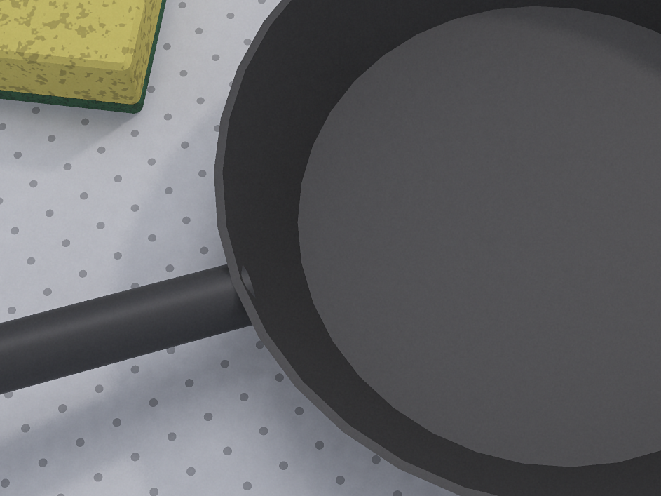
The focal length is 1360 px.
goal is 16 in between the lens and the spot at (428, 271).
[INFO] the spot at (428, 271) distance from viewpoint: 19 in.
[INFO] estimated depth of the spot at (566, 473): 18 in.
